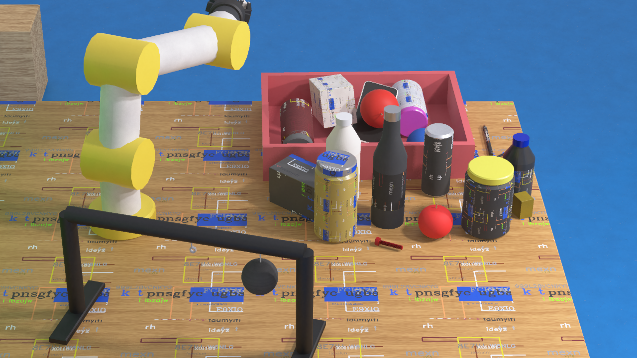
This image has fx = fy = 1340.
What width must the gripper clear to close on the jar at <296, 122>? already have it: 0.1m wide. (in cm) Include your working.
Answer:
True span = 10.0 cm (from the question)
There's nothing to calculate: the width is 10.0 cm.
